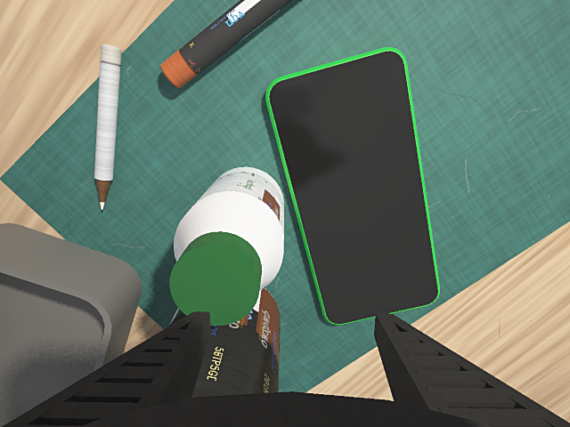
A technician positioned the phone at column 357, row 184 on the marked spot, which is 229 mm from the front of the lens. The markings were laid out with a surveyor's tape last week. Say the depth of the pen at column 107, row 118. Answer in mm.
216
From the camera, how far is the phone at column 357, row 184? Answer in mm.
229
